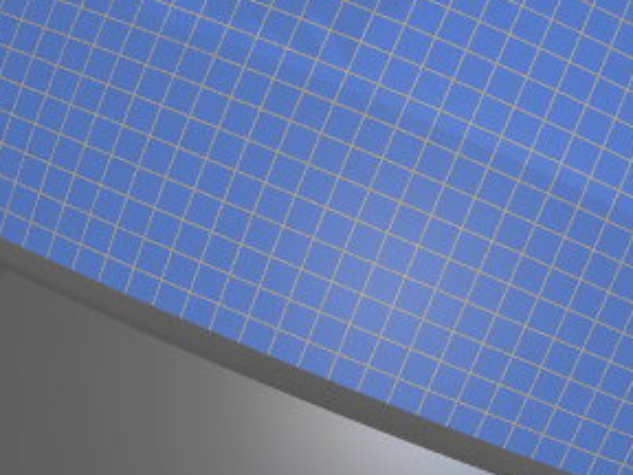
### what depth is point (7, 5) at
It's 95.4 centimeters away.

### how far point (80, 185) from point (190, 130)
Just about 16.7 centimeters.

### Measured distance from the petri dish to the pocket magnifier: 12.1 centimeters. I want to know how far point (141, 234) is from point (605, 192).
Roughly 59.2 centimeters.

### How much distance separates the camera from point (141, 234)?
Around 95.2 centimeters.

